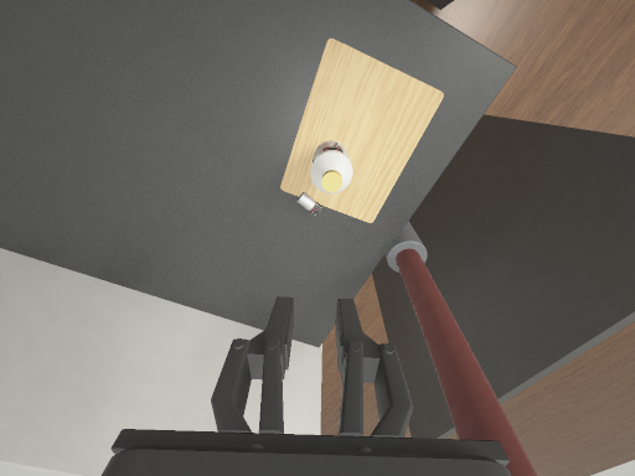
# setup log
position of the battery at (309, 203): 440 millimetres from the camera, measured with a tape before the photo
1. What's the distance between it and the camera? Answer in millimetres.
440 millimetres.
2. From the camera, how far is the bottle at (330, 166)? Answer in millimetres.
319 millimetres.
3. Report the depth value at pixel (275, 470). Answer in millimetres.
62 millimetres.
